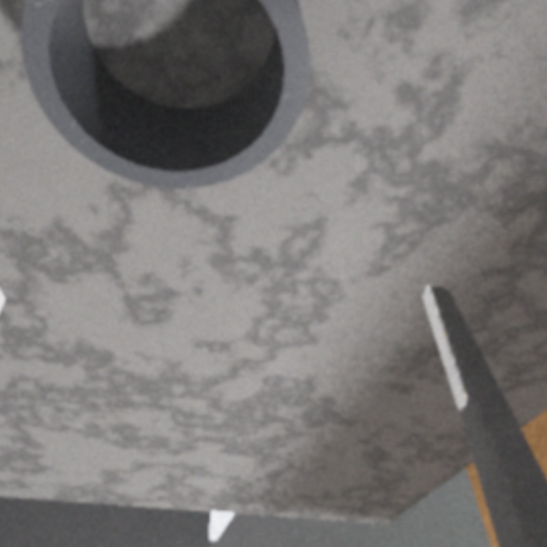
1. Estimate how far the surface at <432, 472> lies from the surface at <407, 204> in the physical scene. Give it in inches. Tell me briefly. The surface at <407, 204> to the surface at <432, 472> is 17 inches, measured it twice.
Straight line: 17 inches.
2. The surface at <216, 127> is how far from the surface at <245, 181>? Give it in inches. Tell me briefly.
2.2 inches
